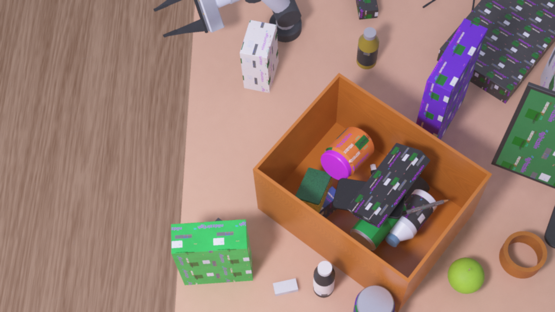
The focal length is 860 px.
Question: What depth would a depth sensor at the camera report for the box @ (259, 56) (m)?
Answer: 1.99

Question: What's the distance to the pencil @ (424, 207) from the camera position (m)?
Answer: 1.85

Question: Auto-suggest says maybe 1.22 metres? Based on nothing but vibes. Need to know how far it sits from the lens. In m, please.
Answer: 1.85

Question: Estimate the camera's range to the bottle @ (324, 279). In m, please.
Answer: 1.8

